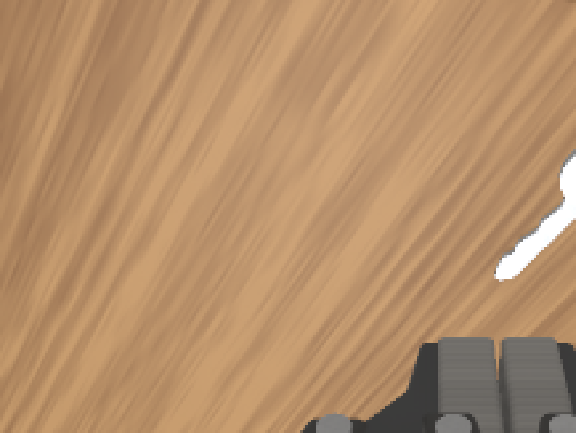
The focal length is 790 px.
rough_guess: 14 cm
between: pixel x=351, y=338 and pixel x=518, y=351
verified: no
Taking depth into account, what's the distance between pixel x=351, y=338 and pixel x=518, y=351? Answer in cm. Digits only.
14.2

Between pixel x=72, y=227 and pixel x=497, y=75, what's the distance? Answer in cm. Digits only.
13.3

